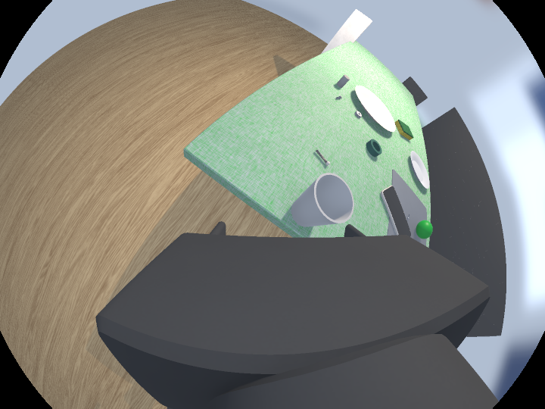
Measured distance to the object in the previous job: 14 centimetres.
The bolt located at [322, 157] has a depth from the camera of 35.9 centimetres.
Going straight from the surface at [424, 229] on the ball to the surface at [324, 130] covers 39.8 centimetres.
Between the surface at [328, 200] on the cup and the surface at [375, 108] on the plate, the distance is 54.9 centimetres.
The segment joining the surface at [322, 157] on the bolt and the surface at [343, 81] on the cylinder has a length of 36.1 centimetres.
